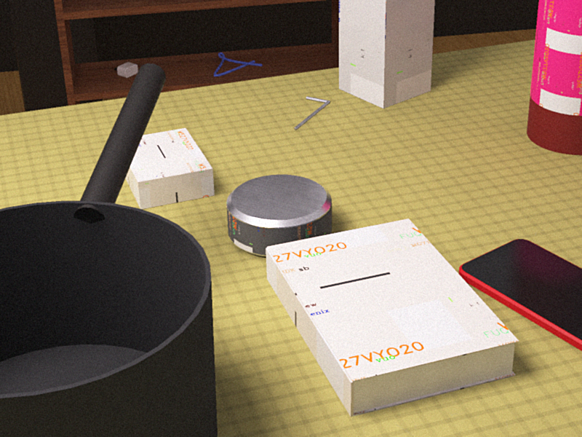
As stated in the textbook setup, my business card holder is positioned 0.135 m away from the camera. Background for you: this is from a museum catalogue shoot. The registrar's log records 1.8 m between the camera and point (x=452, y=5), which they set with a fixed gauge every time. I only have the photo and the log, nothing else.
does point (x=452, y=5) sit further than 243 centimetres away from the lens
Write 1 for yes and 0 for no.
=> 0
